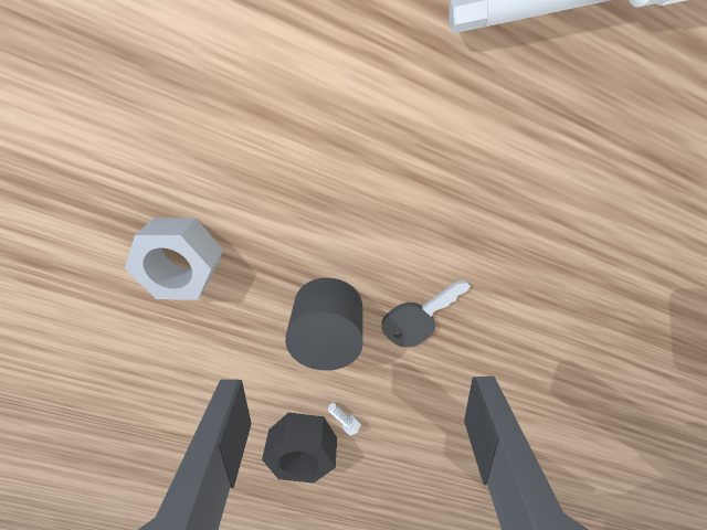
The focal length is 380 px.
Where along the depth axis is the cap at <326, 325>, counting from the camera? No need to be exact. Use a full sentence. The camera sees the cap at <326, 325> at a depth of 16 centimetres.
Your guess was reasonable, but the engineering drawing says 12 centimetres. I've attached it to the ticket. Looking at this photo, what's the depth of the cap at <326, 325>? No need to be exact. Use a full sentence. The z-distance from the camera to the cap at <326, 325> is 12 centimetres.
